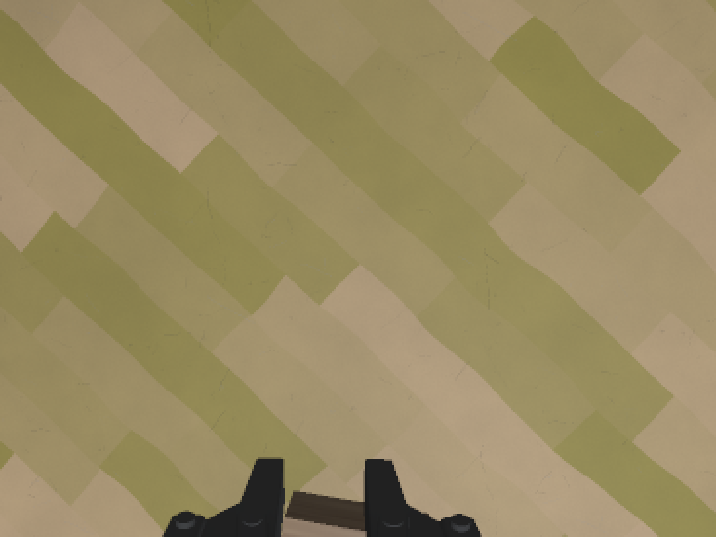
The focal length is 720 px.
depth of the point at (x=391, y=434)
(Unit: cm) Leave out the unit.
29.6
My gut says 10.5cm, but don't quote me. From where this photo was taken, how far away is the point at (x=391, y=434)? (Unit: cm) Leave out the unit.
29.6
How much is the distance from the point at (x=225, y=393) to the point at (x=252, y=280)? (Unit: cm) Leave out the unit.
4.9
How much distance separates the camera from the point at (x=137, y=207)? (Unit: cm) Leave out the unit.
29.5
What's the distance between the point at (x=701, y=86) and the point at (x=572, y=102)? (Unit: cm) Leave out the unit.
4.8
